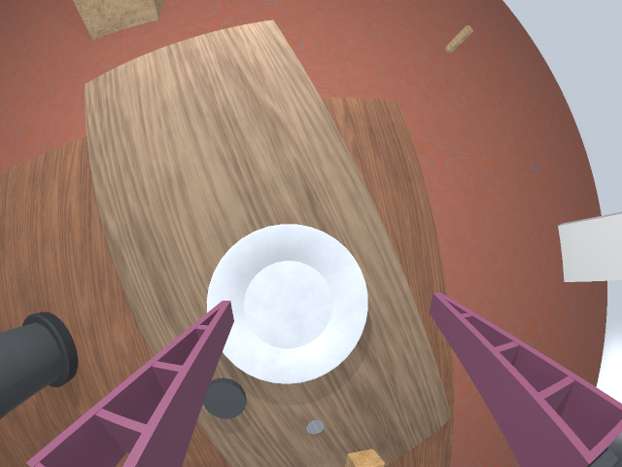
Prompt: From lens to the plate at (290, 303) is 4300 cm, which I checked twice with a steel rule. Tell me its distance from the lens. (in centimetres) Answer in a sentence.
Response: 4300 cm can't be right. It looks like about 25.2 cm.

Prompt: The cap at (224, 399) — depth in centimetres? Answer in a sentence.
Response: The depth is 21.6 cm.

